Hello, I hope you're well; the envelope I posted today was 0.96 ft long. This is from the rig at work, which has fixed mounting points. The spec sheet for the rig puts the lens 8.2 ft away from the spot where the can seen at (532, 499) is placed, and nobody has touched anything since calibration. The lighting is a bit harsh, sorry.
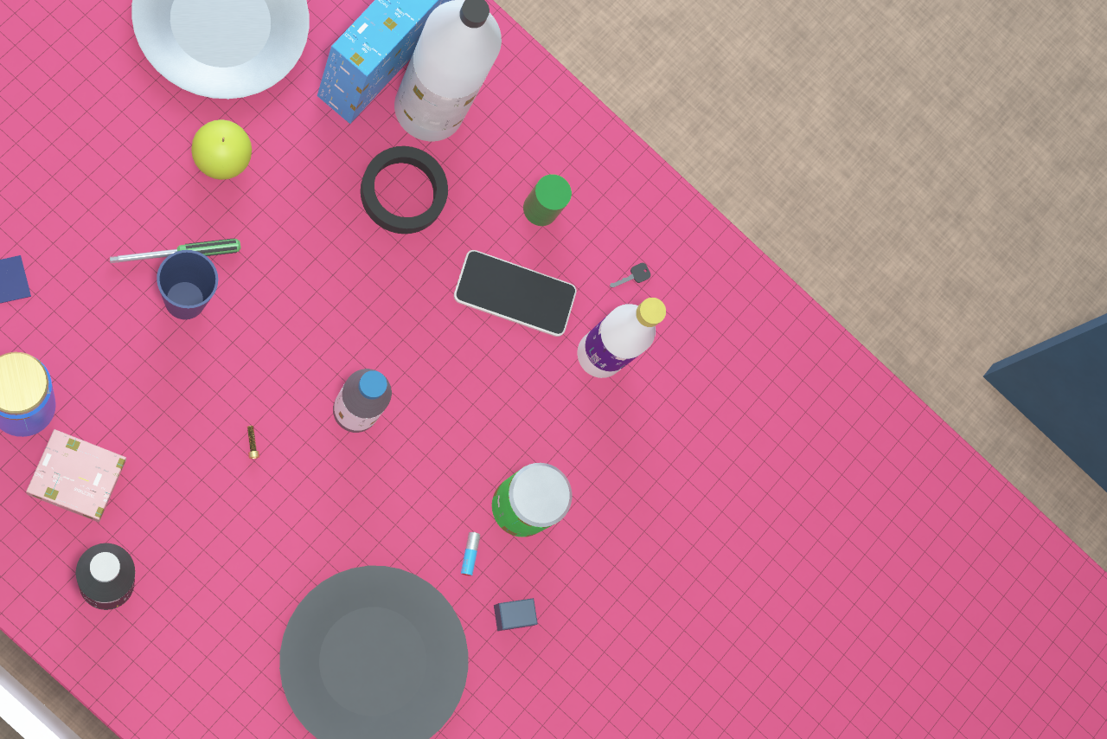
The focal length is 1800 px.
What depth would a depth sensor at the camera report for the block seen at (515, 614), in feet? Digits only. 8.4
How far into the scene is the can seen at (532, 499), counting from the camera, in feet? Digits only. 8.2
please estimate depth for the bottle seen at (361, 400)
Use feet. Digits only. 8
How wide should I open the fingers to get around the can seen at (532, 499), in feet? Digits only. 0.3
